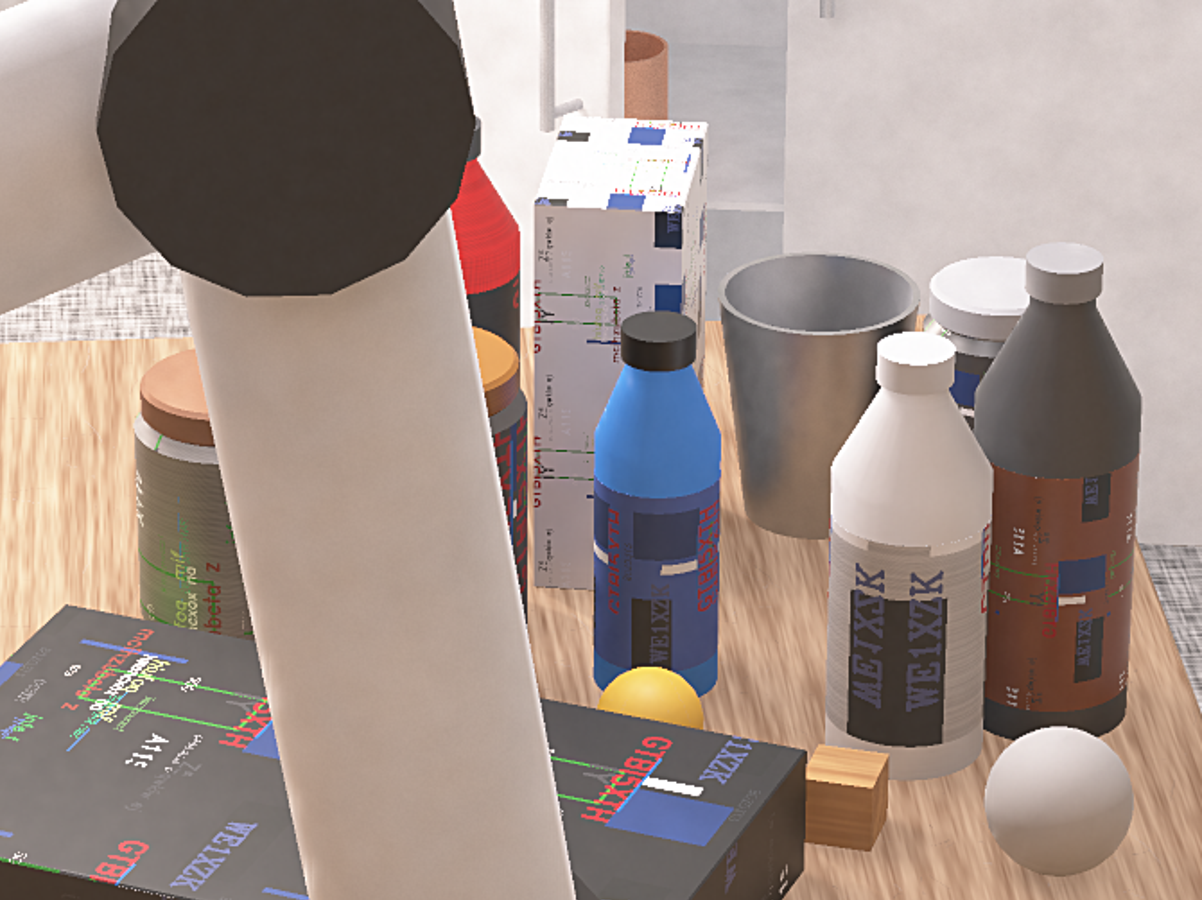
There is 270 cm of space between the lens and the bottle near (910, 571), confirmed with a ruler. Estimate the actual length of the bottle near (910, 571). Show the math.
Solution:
Distance = 270.0 cm (as stated)
Opposite edges: (903, 779), (916, 333)
Size in pixels = √((916 - 903)² + (779 - 333)²) = 446 px
Focal length ≈ 5740 px
True size = distance · size in pixels / focal length = 270.0 · 446 / 5740 = 21.0 cm
